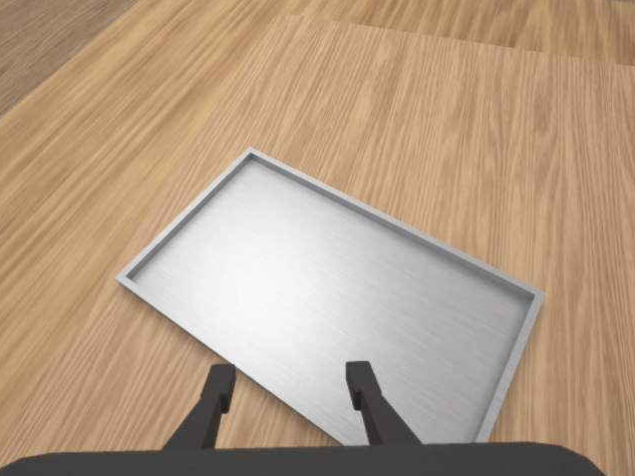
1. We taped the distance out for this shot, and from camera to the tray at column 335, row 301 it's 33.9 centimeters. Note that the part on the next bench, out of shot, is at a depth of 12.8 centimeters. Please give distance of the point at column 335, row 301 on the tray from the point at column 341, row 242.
5.8 centimeters
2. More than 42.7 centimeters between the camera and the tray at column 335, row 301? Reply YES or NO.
NO
